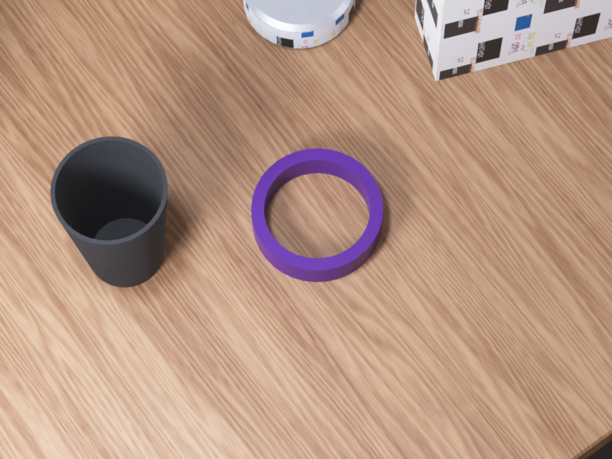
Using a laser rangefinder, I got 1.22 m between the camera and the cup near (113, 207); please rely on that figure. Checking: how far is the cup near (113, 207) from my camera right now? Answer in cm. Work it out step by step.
Distance from the camera = 122.0 cm (your figure)
No estimate is needed, so the answer is 122.0 cm.
